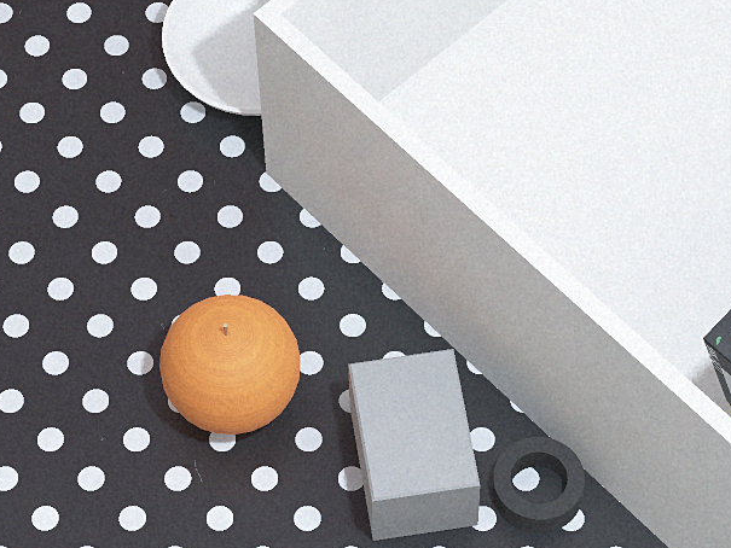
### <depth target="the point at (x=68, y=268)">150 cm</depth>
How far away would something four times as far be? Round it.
600 cm.

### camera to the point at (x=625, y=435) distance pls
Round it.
137 cm.

